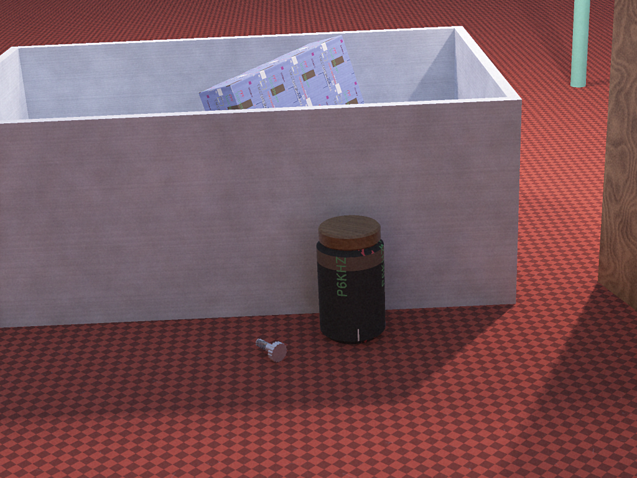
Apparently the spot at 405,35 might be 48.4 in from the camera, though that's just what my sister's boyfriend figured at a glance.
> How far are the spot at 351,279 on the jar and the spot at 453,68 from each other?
19.9 in.
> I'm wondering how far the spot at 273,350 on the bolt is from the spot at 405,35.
22.2 in.
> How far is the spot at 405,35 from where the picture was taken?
54.7 in.
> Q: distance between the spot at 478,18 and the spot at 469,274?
67.2 in.
